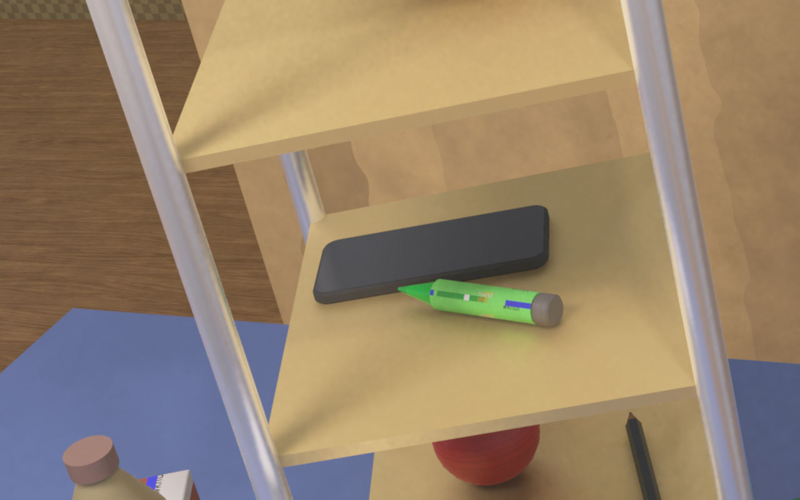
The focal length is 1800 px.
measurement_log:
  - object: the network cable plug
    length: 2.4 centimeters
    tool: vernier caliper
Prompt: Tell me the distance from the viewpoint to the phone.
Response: about 110.2 centimeters

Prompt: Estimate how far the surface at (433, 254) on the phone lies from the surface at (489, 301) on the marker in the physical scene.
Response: about 9 centimeters

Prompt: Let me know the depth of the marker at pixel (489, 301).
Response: about 102.3 centimeters

